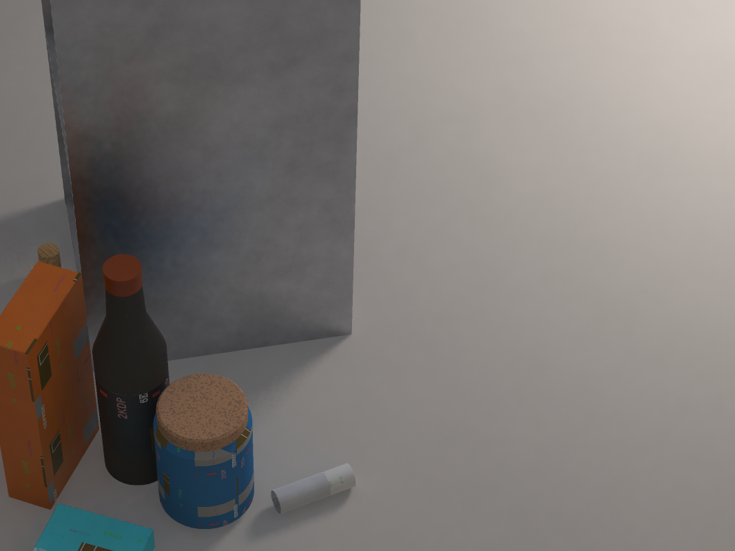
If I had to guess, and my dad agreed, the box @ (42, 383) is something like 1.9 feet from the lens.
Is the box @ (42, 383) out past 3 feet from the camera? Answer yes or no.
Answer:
Yes.
